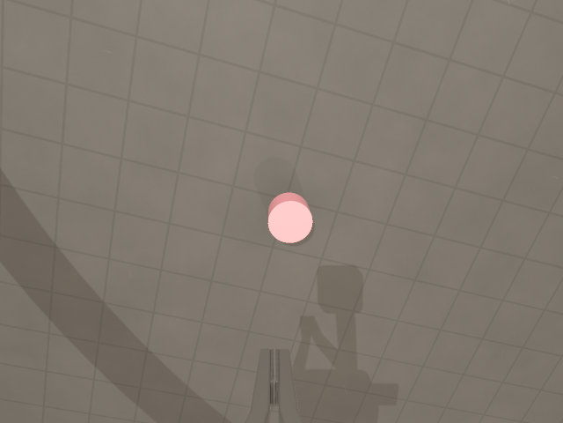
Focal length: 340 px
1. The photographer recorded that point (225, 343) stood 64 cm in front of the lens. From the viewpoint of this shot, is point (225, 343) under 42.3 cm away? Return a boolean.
False
